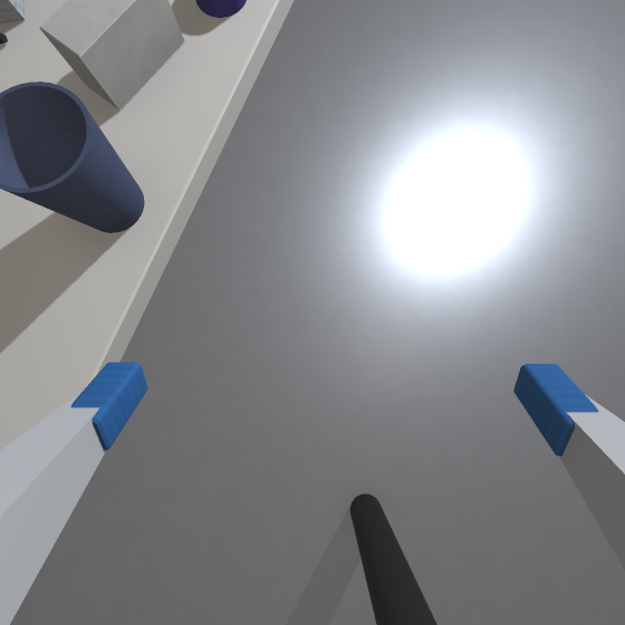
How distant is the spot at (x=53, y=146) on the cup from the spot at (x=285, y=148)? around 41.5 inches
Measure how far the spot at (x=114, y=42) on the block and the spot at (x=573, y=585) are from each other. around 59 inches
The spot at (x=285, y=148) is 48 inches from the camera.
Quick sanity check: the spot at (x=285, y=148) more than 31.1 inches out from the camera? yes
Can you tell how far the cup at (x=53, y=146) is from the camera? around 10.6 inches
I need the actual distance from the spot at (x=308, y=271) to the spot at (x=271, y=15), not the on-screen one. around 32.4 inches
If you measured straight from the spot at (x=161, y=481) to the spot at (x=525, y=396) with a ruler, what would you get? around 47 inches
